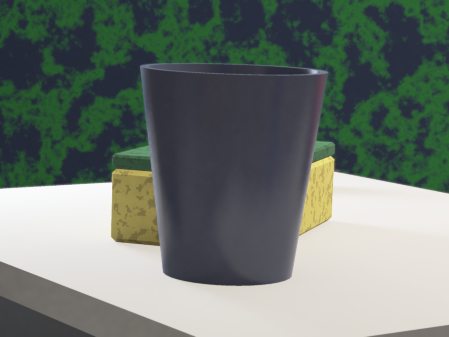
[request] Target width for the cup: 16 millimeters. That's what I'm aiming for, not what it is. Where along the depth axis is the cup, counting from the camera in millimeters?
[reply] Approx. 510mm
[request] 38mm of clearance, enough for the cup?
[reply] Nope
